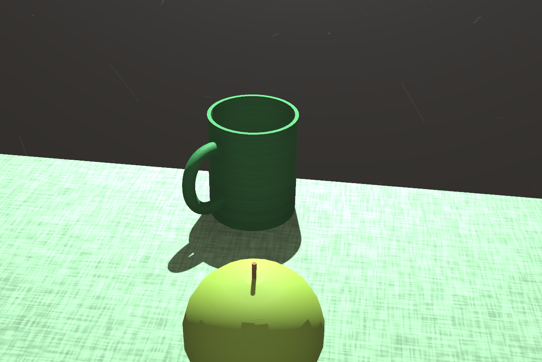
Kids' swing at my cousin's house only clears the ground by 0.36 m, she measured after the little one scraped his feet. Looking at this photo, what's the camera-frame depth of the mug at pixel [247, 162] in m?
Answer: 0.5
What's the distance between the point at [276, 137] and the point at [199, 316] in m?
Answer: 0.18
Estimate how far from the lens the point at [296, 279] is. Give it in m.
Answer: 0.38
